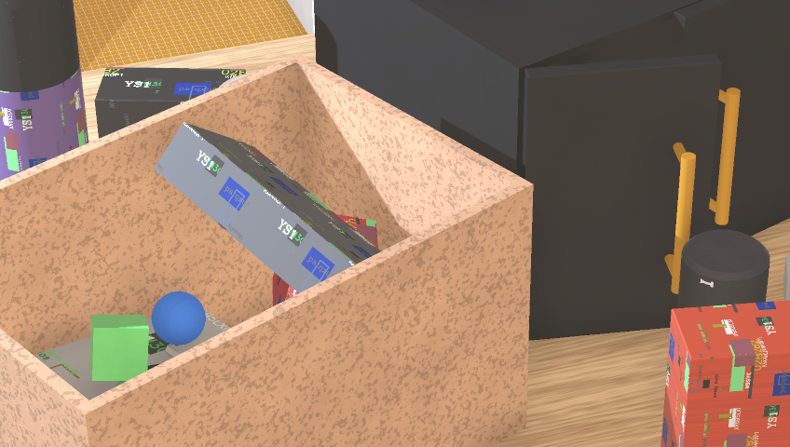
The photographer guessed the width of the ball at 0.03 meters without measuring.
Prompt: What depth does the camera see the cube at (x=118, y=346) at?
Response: It's roughly 1.43 meters from the lens.

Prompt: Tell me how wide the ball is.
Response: Approximately 0.04 meters.

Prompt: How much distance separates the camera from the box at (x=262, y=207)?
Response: About 1.43 meters.

